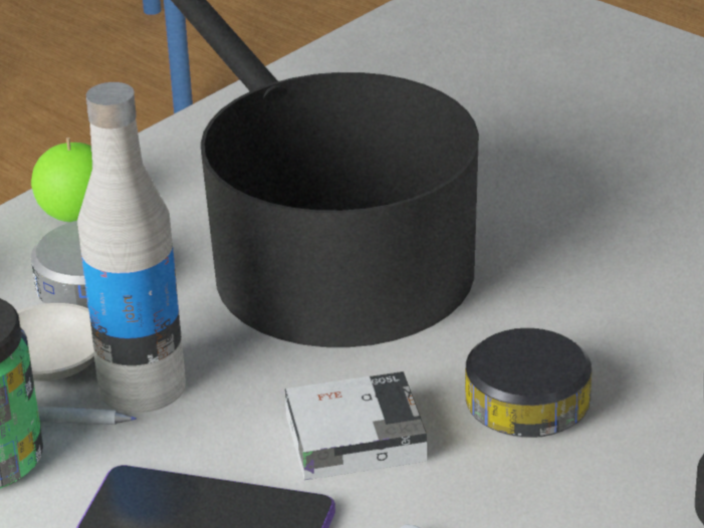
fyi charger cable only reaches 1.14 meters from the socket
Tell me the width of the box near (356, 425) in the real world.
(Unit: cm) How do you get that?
Distance from the camera ≈ 133.4 cm
Edge pixels: (292, 434), (419, 415)
Size in pixels = √((419 − 292)² + (434 − 415)²) = 128 px
Focal length ≈ 2040 px
True size = distance from the camera × size in pixels / focal length = 133.4 × 128 / 2040 = 8.4 cm
